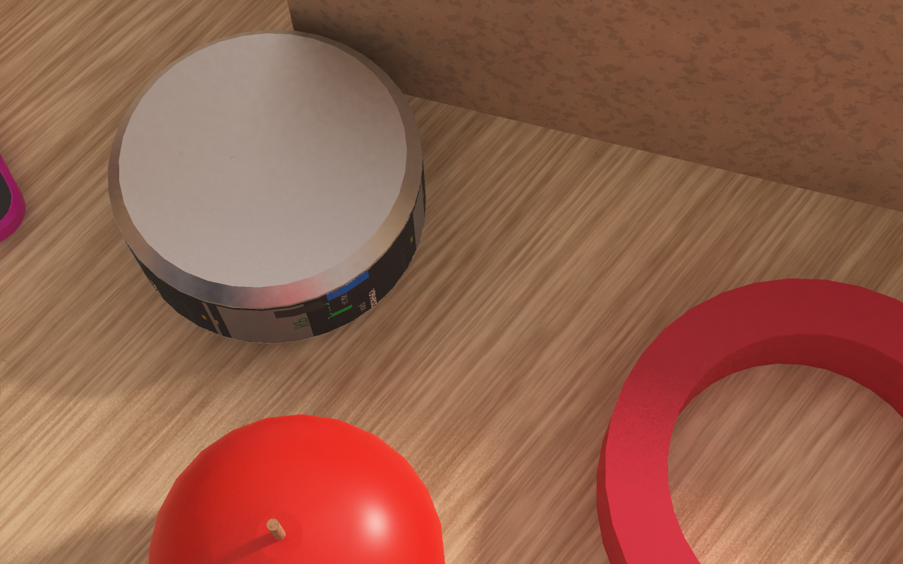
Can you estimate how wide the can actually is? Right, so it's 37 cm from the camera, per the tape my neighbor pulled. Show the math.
Distance from the camera = 37.0 cm (from the question)
Opposite edges: (112, 205), (423, 168)
Size in pixels = sqrt((423 - 112)^2 + (205 - 168)^2) = 313 px
Focal length ≈ 1250 px
Actual size = distance from the camera * size in pixels / focal length = 37.0 * 313 / 1250 = 9.3 cm
